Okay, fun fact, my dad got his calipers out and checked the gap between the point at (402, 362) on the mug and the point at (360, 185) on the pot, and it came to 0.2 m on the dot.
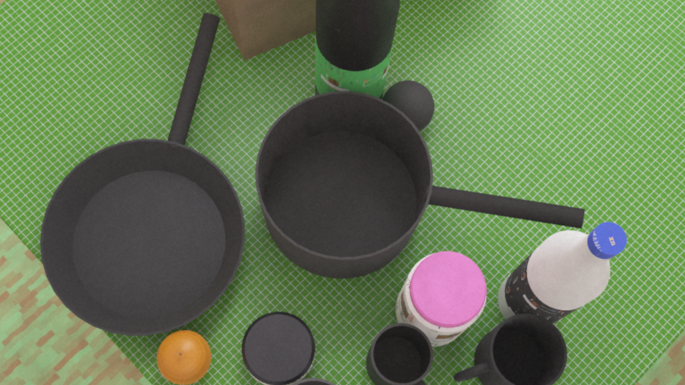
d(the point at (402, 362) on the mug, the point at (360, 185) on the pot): 0.2 m
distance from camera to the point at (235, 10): 0.92 m
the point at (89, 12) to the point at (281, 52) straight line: 0.23 m
